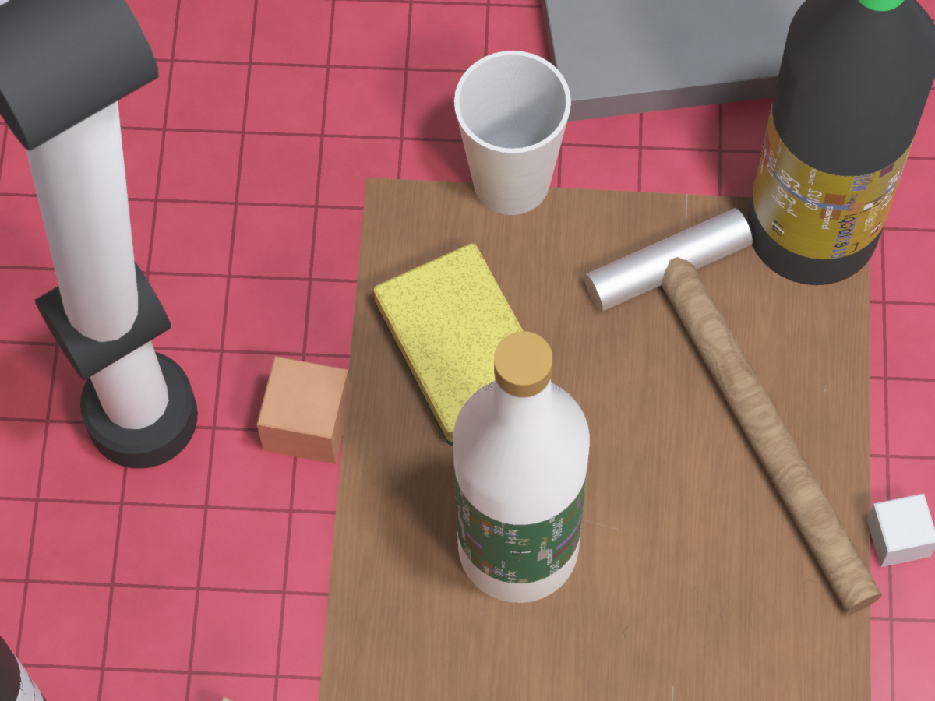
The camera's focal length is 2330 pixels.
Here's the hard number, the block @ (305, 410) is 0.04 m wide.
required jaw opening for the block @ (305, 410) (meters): 0.04
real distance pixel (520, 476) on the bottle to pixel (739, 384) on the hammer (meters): 0.19
